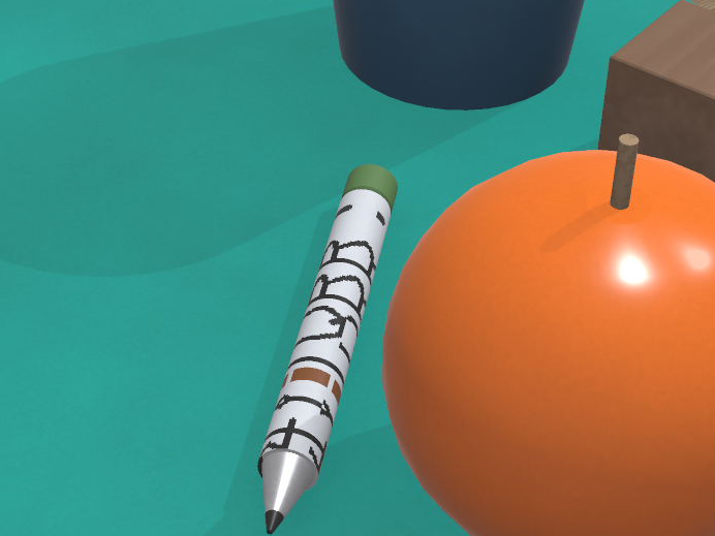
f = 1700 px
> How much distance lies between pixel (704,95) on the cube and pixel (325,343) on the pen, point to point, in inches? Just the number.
3.2
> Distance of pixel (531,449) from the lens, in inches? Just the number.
8.4
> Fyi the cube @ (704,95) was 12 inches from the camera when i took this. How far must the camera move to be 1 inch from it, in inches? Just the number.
11
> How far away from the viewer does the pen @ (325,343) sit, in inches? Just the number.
10.9
